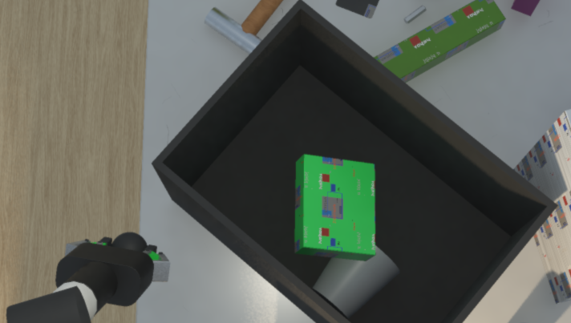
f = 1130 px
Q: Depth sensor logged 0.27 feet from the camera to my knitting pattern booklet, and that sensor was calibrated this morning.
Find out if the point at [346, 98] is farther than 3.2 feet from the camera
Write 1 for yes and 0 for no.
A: 1
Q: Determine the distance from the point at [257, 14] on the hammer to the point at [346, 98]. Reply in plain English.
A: Estimated: 0.5 feet.
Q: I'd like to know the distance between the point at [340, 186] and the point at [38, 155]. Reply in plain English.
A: Looks like 3 feet.
